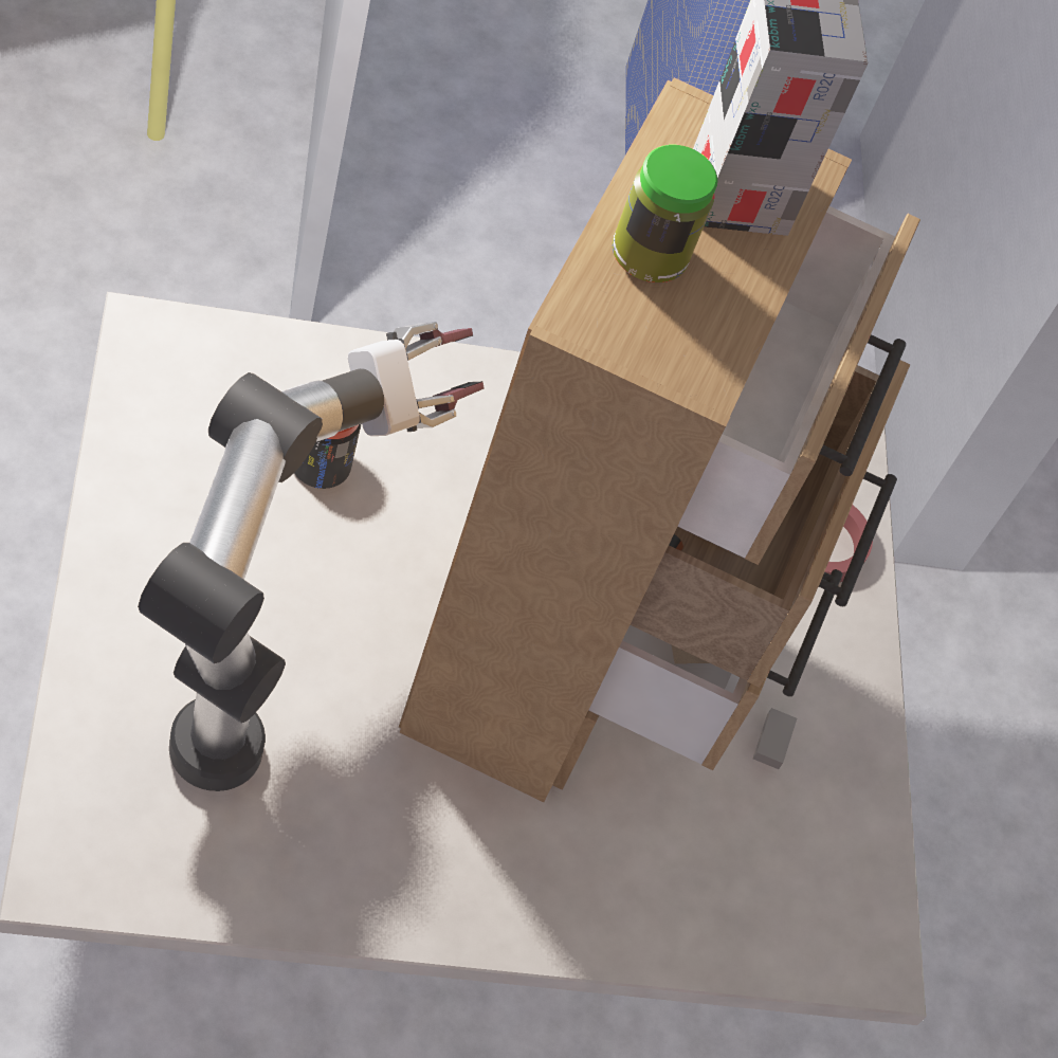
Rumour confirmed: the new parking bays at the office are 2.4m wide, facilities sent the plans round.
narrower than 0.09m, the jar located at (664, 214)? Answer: yes
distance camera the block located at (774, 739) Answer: 2.25m
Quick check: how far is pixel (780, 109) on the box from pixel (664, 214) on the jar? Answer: 0.12m
